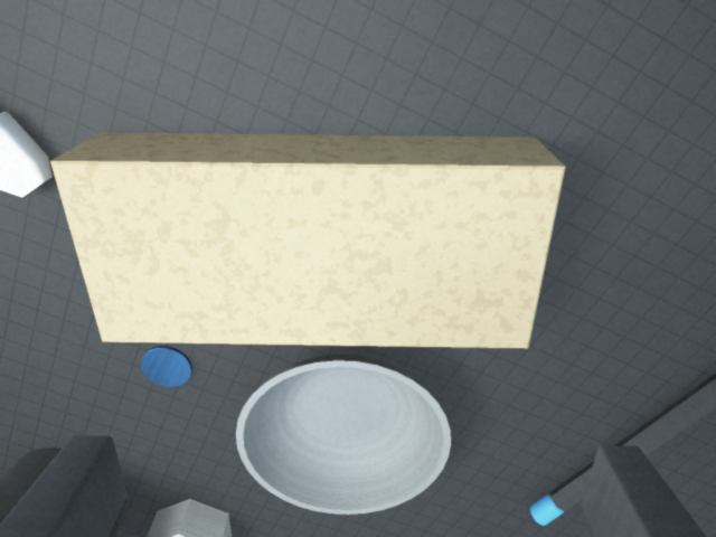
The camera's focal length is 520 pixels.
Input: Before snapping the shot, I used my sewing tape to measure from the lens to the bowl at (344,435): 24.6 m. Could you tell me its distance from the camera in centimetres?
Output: 24.6 m can't be right. It looks like about 24.6cm.
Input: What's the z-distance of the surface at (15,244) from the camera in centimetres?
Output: It's roughly 20.4cm from the lens.
